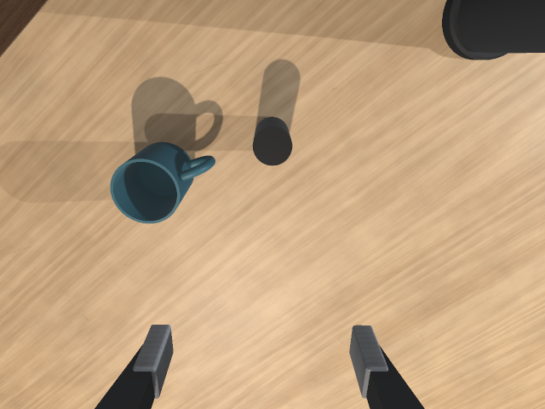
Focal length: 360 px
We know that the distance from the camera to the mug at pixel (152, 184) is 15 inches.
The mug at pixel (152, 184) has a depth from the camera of 15 inches.
